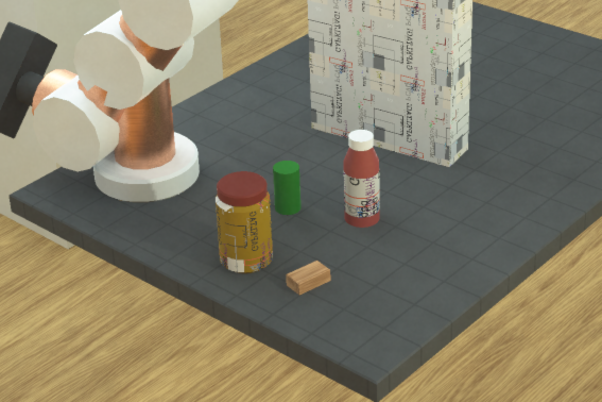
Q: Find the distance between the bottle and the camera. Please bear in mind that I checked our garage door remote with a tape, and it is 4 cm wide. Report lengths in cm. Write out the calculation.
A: True size ≈ 4.2 cm
Endpoints: (344, 178), (378, 178)
Size in the image = 378 − 344 = 34 px
Focal length ≈ 1410 px
Distance = focal length × true size / size in the image = 1410 × 4.2 / 34 = 174.2 cm
